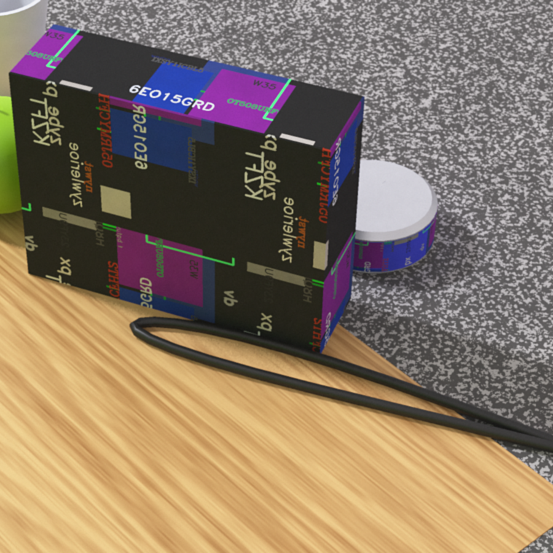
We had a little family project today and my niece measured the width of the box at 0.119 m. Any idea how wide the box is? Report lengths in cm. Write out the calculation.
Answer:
Real size = 11.9 cm (as stated)
Answer: 11.9 cm
